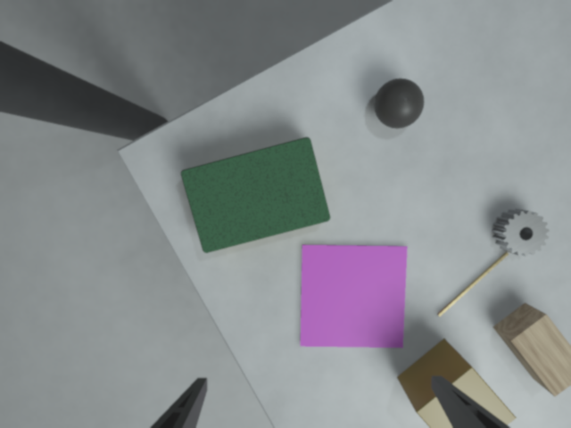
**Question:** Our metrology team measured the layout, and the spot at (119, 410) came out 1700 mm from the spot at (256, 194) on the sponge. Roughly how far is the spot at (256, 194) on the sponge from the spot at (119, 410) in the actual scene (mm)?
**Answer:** 1700 mm.

